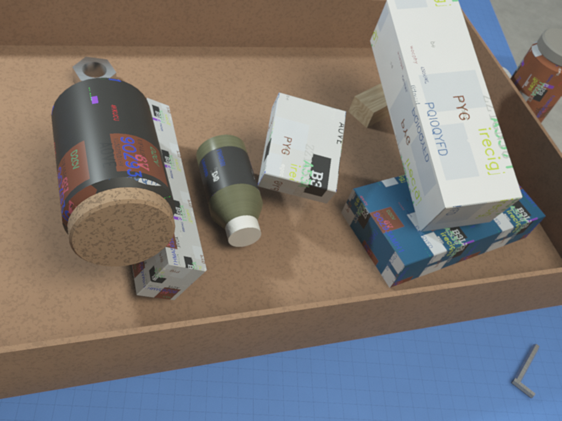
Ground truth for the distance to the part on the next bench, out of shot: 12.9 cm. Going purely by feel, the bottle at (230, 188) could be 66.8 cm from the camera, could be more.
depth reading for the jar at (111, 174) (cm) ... 42.6
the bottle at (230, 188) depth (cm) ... 54.8
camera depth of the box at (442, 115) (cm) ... 54.7
